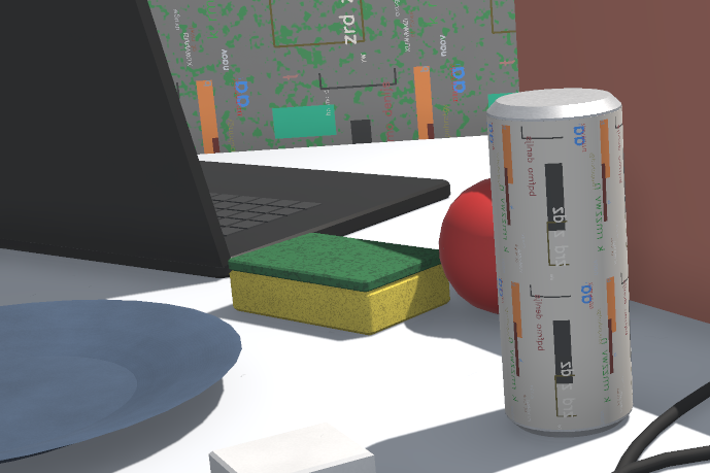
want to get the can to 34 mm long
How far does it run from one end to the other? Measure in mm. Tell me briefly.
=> Estimated 138 mm.
